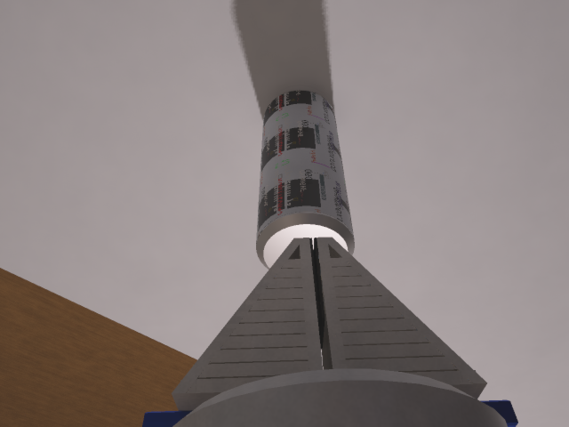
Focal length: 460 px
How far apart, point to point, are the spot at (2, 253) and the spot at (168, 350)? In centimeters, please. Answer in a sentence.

It's about 191 cm.

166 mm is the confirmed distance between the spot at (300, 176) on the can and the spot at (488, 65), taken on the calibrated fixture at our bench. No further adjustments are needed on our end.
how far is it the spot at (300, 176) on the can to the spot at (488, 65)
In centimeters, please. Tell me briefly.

Straight line: 16.6 cm.

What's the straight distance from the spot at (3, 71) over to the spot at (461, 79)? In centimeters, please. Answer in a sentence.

It comes to 31.7 cm.

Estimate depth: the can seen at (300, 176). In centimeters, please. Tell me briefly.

Depth: 25.2 cm.

